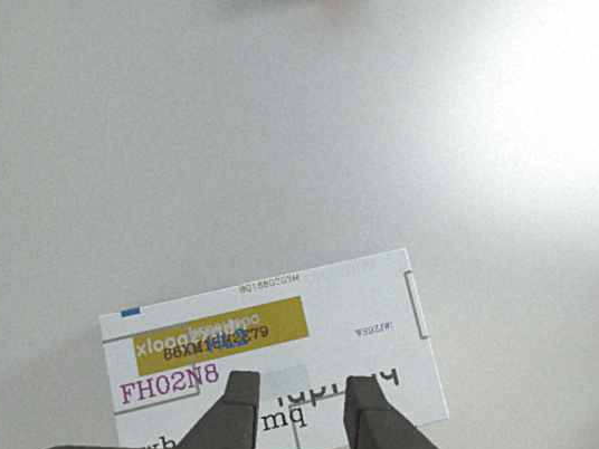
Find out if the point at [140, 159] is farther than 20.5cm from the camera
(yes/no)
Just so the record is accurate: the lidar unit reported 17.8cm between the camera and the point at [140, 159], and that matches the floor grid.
No

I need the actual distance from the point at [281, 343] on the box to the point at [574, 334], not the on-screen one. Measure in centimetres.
13.6cm

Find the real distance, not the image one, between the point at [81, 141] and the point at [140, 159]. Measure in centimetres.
2.7cm

